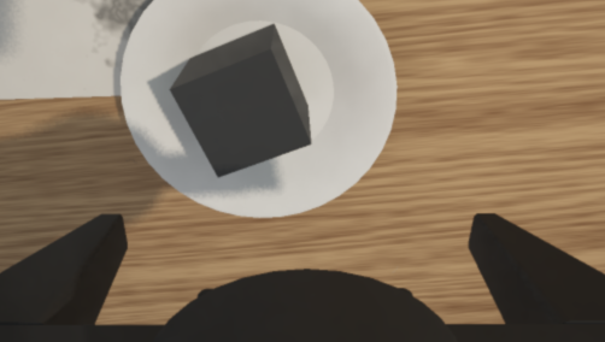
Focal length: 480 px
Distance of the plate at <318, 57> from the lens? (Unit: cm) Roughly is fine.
27 cm
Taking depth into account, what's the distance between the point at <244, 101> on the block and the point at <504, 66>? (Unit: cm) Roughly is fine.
16 cm
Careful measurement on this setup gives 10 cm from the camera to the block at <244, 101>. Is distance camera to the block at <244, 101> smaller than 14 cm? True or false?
true
